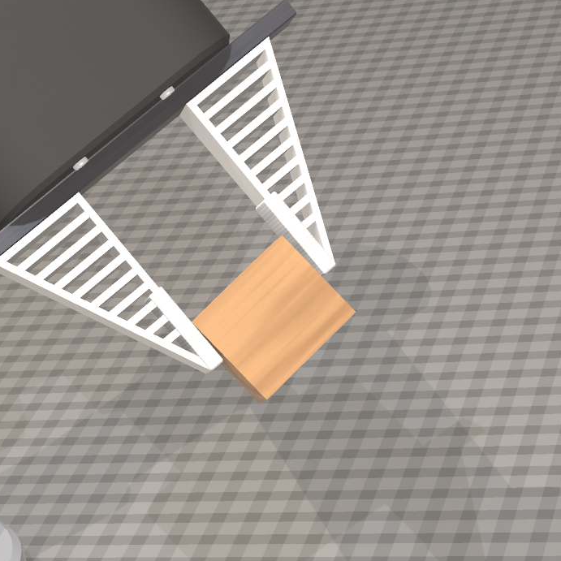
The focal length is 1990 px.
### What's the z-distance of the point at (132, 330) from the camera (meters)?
It's about 0.603 metres away.

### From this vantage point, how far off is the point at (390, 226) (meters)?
About 1.439 metres from the camera.

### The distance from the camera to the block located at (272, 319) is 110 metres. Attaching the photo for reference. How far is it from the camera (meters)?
It looks closer to 0.61 metres, so I'd double-check that 110 metres.

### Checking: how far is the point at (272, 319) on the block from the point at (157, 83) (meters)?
roughly 0.08 metres

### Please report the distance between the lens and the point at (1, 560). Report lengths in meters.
I'd say 1.09 metres.

